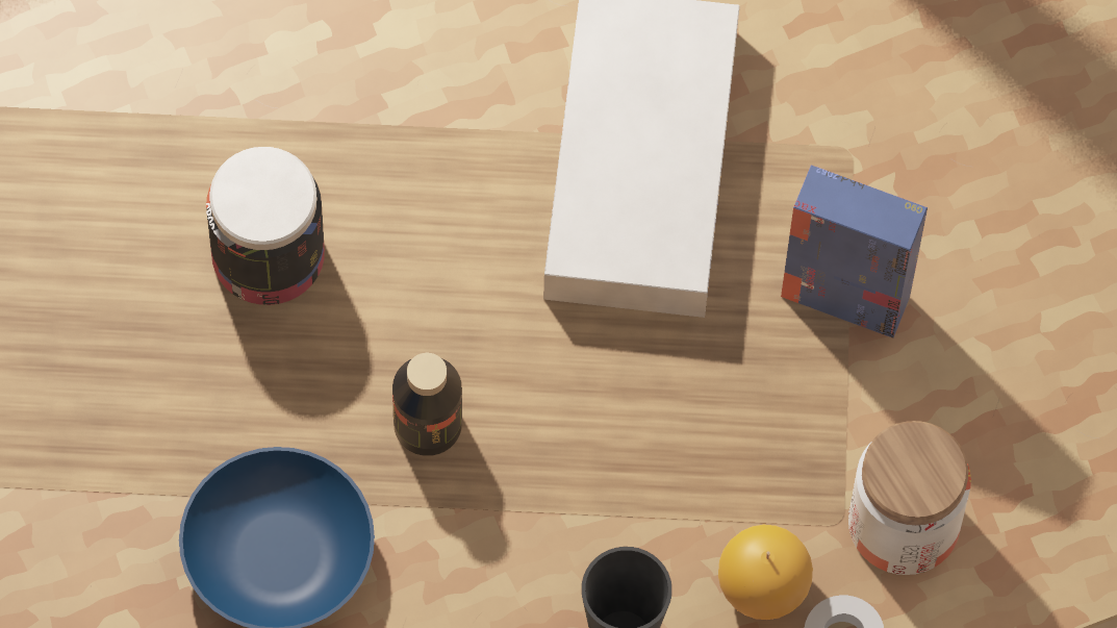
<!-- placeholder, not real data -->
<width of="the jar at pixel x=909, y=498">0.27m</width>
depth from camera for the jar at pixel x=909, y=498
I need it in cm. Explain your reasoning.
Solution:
Real size ~ 8.4 cm
Endpoints: (855, 485), (965, 511)
Size in pixels = sqrt((965 - 855)**2 + (511 - 485)**2) = 113 px
Focal length ~ 5390 px
Distance = focal length * real size / size in pixels = 5390 * 8.4 / 113 = 400.7 cm
